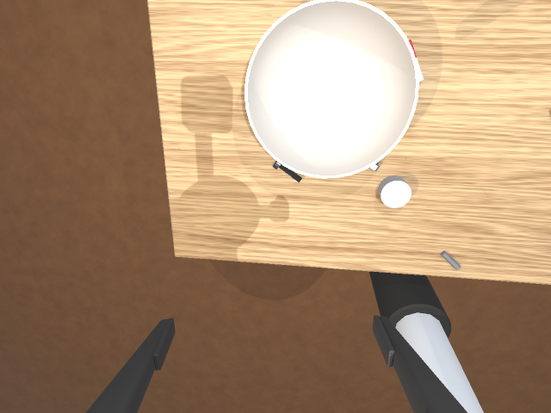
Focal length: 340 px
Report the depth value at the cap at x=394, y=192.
0.411 m
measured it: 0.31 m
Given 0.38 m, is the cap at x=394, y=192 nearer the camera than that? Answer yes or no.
yes
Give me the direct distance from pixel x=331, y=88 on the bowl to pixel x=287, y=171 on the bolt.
0.082 m
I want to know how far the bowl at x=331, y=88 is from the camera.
0.294 m
